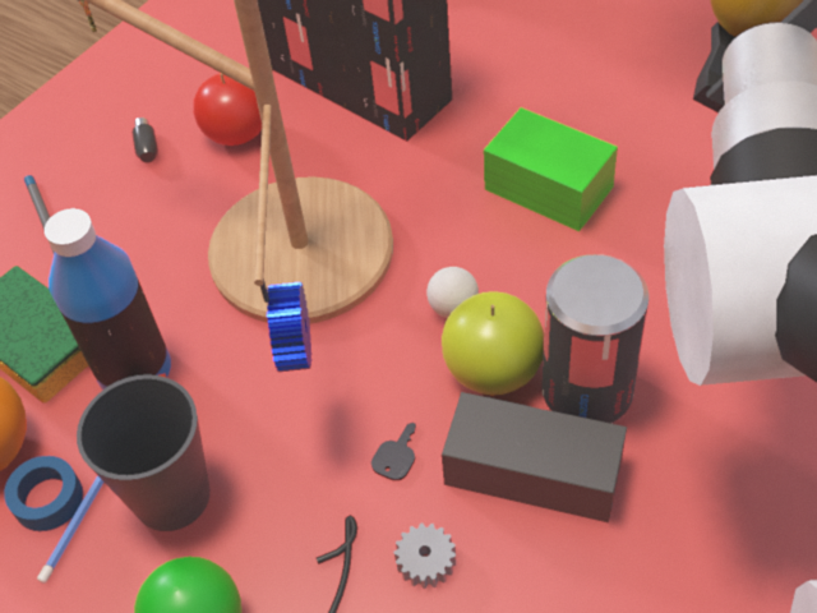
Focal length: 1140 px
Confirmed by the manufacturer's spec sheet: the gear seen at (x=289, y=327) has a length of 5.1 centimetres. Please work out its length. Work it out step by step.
True size ≈ 5.1 cm, as given
No estimate is needed, so the answer is 5.1 cm.
